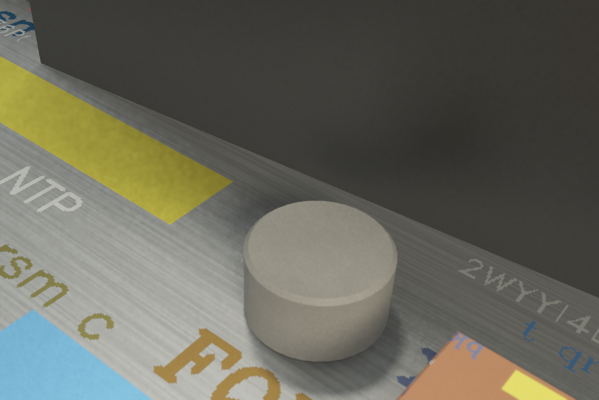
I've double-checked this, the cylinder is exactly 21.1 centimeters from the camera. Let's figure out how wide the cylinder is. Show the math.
Depth = 21.1 cm (from the question)
Edges: (243, 281), (393, 281)
Size in the image = 393 − 243 = 150 px
Focal length ≈ 790 px
Physical size = depth × size in the image ÷ focal length = 21.1 × 150 ÷ 790 = 4.0 cm
